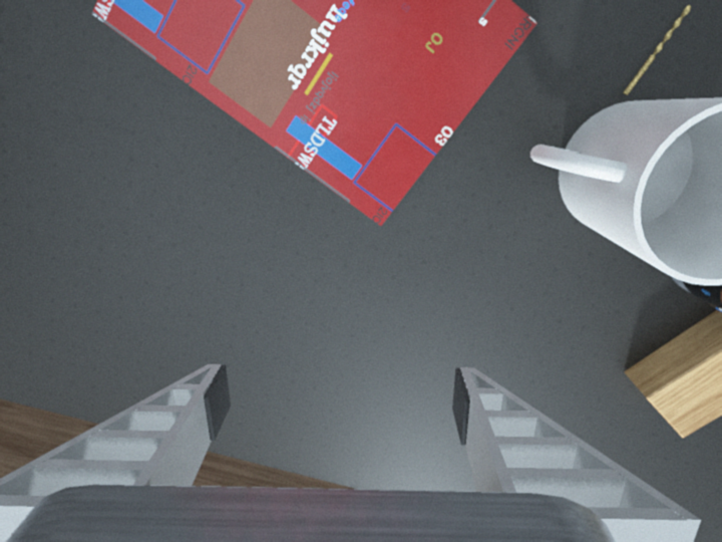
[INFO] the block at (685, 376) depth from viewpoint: 32.5 centimeters
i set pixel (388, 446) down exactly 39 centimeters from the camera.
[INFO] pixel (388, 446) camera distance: 39 centimeters
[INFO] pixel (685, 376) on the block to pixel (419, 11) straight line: 29.6 centimeters
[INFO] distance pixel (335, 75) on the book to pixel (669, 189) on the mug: 23 centimeters
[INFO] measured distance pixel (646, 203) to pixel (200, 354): 34.9 centimeters
